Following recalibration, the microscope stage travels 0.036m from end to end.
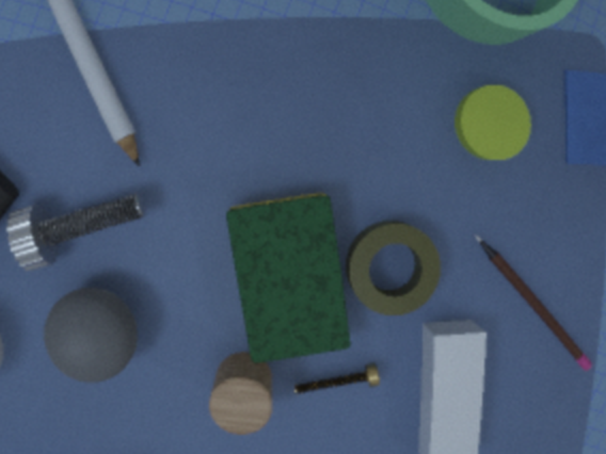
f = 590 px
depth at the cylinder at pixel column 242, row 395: 0.318m
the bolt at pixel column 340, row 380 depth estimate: 0.359m
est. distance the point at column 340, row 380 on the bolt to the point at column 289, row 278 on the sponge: 0.079m
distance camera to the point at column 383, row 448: 0.376m
